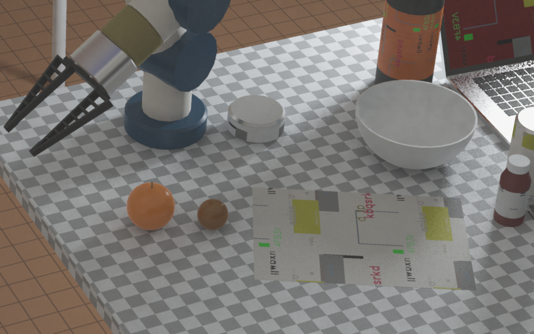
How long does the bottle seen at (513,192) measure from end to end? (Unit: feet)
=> 0.3 feet
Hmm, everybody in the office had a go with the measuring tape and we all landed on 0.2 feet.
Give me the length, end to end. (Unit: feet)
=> 0.2 feet
